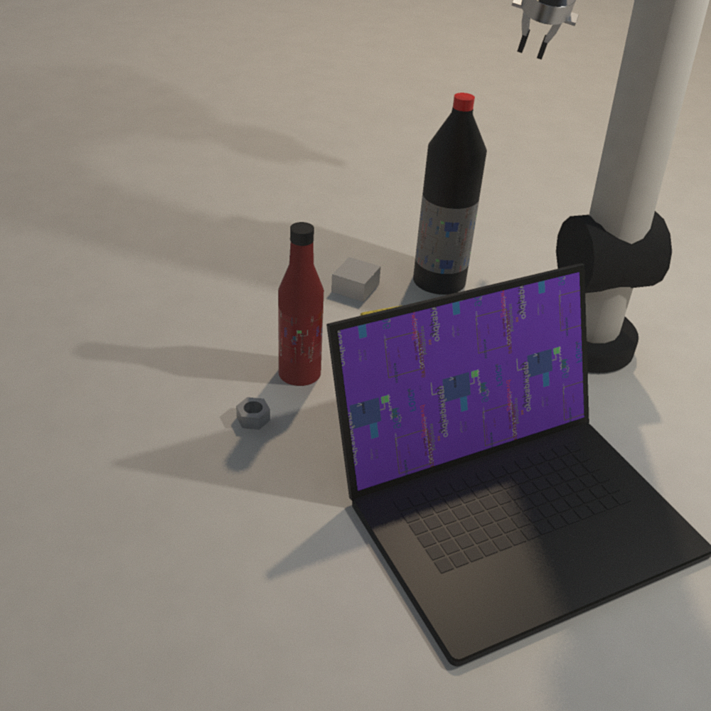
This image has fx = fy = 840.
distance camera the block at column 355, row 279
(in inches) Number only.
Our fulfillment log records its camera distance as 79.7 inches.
79.7
